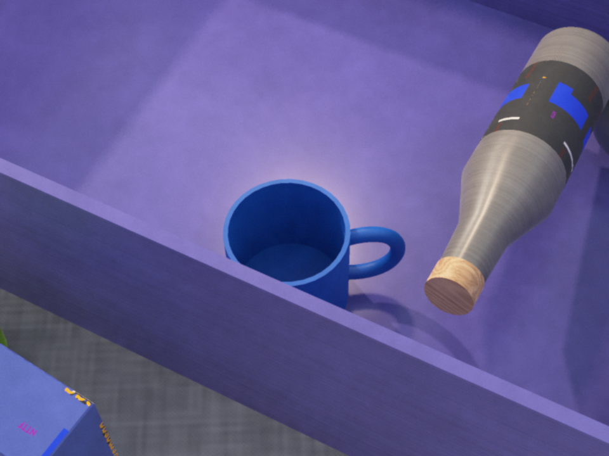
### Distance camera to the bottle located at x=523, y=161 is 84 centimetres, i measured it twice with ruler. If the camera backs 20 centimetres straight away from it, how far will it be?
104 centimetres

